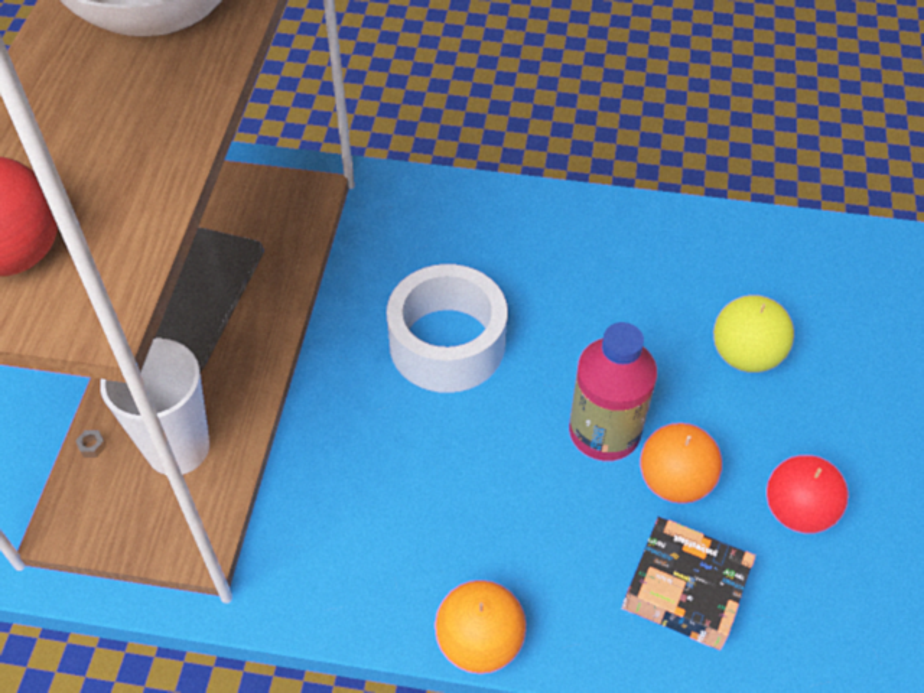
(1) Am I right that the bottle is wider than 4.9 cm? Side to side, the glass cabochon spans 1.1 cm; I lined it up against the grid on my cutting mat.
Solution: Yes
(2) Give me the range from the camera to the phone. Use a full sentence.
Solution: The camera sees the phone at a depth of 99.8 cm.
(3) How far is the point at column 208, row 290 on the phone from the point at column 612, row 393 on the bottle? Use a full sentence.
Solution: A straight line from the point at column 208, row 290 on the phone to the point at column 612, row 393 on the bottle would be 37.8 cm long.
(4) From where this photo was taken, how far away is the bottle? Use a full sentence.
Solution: The camera is separated from the bottle by 85 cm.
